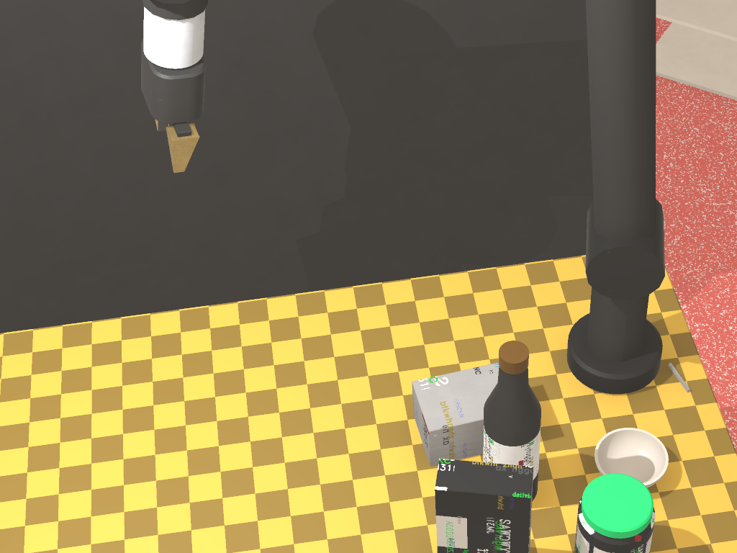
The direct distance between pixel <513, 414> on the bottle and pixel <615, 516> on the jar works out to 14 cm.
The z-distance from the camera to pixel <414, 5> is 187 cm.
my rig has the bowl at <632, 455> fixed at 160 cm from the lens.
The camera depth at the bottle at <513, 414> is 146 cm.
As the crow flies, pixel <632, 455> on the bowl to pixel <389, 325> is 34 cm.
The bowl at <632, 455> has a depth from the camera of 160 cm.
